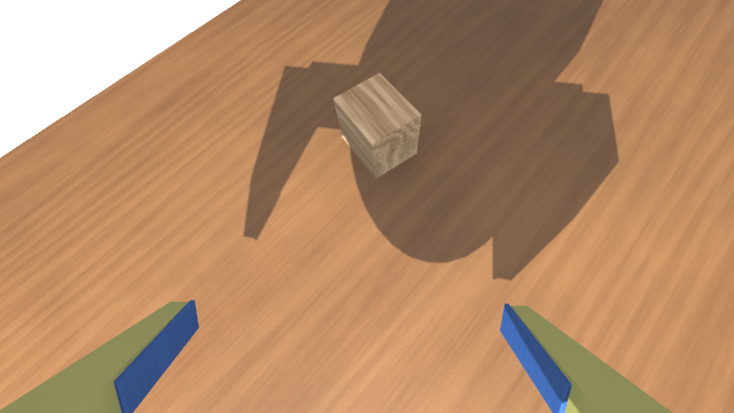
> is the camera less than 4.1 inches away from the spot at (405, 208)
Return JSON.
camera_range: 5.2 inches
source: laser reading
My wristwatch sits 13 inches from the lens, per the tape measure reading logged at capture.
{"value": false}
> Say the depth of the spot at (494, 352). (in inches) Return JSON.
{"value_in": 4.2}
